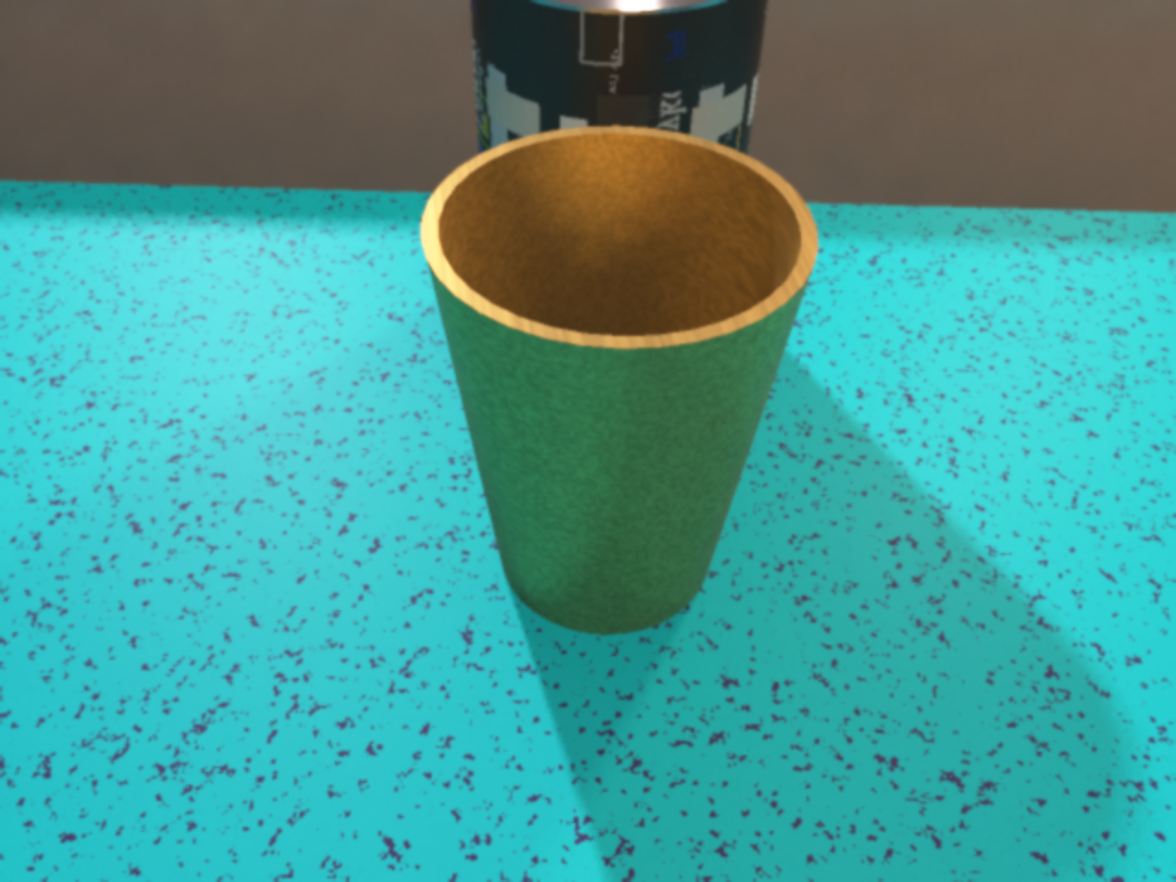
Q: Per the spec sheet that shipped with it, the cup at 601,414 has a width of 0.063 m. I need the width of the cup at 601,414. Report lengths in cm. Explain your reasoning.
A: Actual span = 6.3 cm (as stated)
So the width is 6.3 cm.
